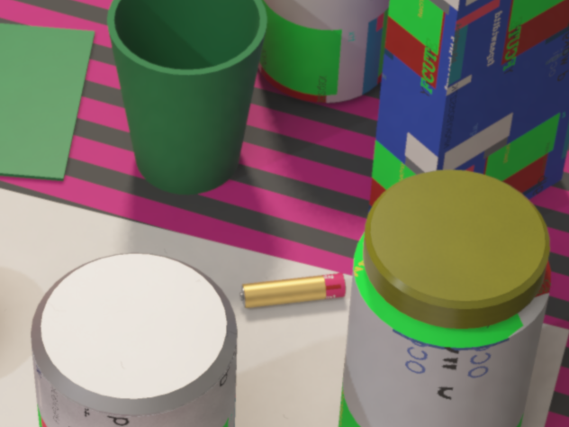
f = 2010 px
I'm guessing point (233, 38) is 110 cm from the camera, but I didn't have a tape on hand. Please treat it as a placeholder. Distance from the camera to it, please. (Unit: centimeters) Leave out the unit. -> 89.2
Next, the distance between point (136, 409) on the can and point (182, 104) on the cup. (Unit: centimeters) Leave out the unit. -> 19.6
